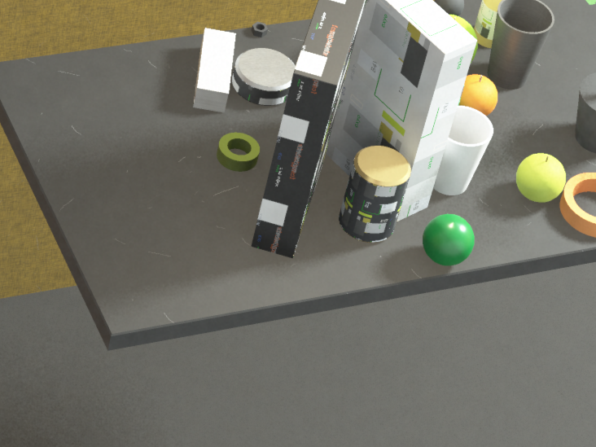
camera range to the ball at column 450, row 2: 4.1 m
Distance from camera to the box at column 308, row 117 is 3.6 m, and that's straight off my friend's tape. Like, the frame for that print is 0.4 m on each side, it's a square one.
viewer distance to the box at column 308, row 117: 3.6 m
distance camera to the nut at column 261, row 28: 4.1 m
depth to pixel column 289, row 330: 4.8 m
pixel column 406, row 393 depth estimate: 4.8 m
